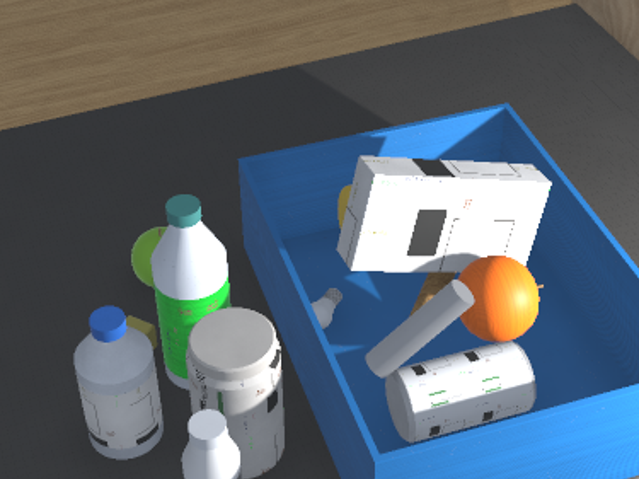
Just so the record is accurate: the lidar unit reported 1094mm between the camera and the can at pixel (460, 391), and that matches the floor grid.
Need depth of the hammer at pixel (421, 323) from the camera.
1073mm.
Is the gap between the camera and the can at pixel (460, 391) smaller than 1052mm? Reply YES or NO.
NO.
